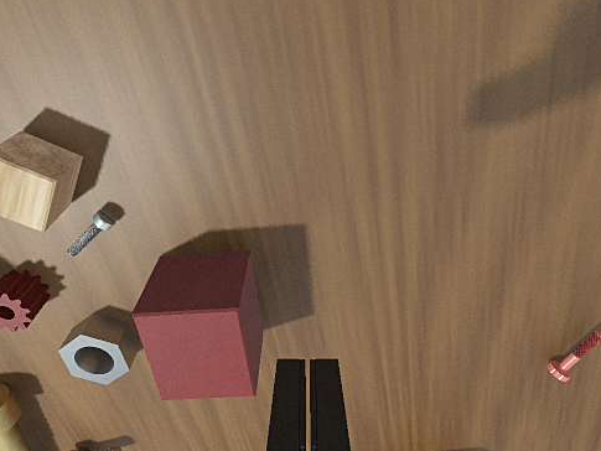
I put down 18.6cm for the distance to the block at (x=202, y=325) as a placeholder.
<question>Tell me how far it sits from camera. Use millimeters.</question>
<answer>Seen from the camera, the block at (x=202, y=325) lies at a depth of 190 mm.</answer>
